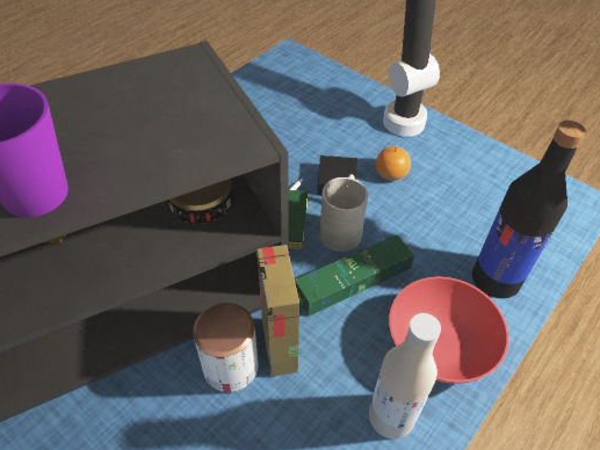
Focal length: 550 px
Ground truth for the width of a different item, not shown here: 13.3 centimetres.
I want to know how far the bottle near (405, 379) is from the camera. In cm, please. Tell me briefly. It's roughly 57.9 centimetres from the lens.
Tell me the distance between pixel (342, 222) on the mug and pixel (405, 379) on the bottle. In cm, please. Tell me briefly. That's roughly 30.2 centimetres.
